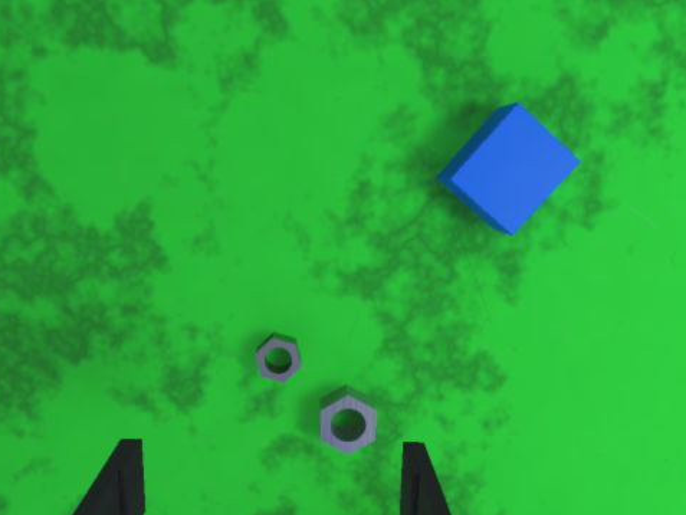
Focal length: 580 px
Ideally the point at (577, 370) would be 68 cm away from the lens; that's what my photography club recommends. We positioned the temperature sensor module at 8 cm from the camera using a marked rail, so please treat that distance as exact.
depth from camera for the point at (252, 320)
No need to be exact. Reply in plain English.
Its depth is about 27 cm.

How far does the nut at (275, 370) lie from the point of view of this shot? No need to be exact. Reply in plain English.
Roughly 27 cm.

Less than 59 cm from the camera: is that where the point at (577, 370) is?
yes

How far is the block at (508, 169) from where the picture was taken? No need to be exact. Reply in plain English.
Close to 24 cm.

